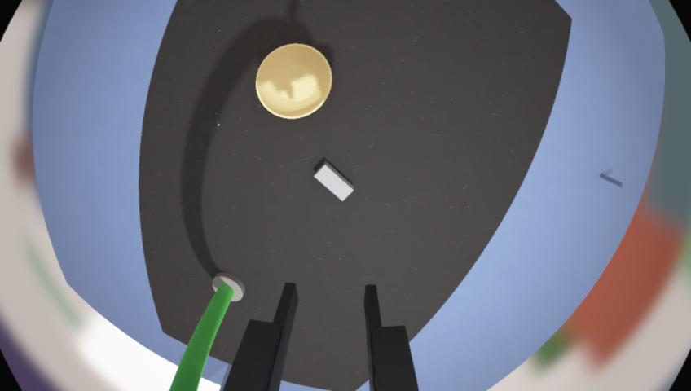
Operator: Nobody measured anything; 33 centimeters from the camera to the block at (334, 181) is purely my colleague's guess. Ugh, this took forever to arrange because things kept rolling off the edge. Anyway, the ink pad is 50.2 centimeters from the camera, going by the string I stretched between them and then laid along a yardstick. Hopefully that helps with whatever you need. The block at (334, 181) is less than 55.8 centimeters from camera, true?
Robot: yes
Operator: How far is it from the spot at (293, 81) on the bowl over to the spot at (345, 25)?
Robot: Roughly 13.8 centimeters.
